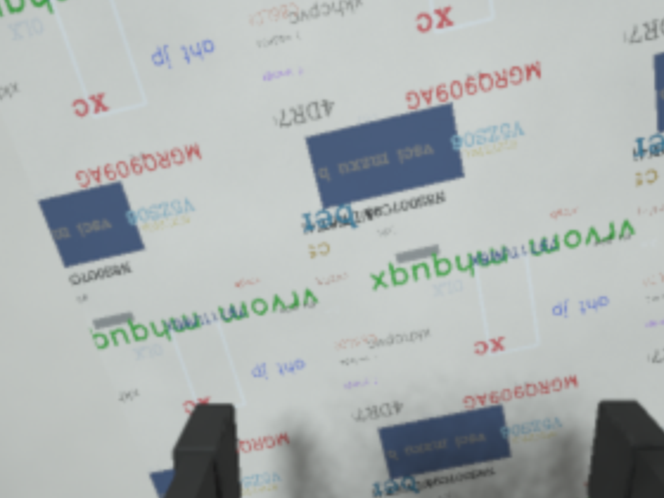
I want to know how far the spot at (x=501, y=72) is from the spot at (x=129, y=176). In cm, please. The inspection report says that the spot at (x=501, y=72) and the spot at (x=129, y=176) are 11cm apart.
11
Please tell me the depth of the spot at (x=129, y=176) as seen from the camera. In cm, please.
18.9
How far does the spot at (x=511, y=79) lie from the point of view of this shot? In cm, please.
17.8
